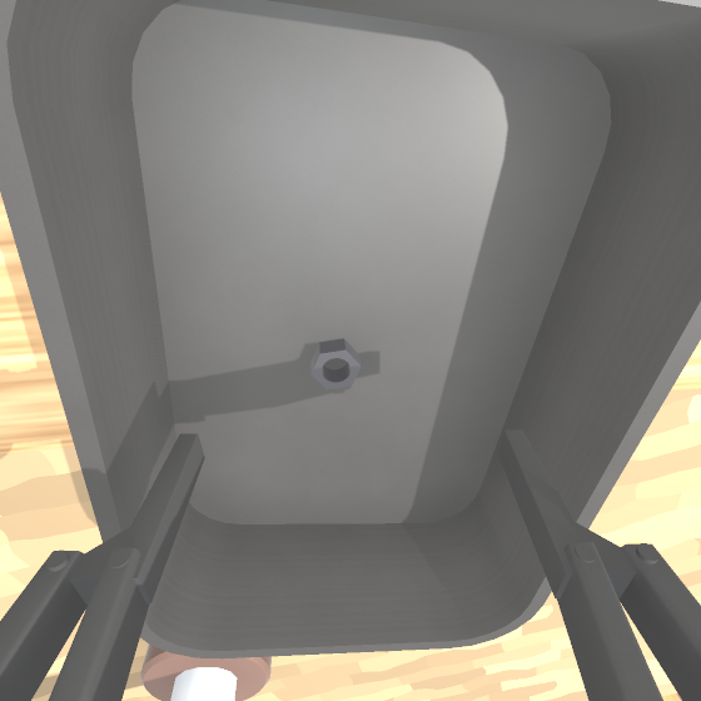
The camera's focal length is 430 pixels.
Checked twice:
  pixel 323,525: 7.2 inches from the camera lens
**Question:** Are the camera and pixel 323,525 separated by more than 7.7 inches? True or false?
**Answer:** False.

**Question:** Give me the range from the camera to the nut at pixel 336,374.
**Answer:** 5.5 inches.

